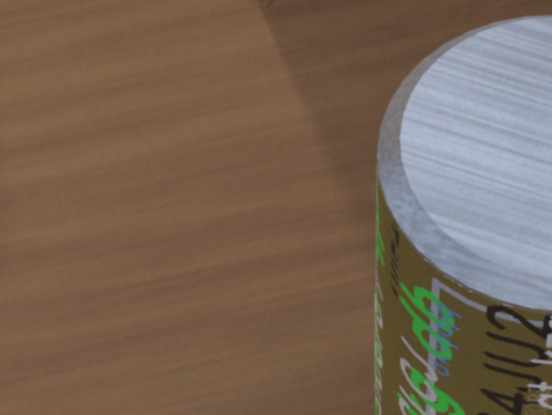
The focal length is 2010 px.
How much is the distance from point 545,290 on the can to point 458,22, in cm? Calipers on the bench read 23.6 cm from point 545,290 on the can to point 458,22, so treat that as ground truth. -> 23.6 cm.
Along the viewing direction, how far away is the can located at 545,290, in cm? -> 39.7 cm.
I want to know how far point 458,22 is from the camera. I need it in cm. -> 62.1 cm.
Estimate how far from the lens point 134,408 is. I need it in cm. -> 54.7 cm.
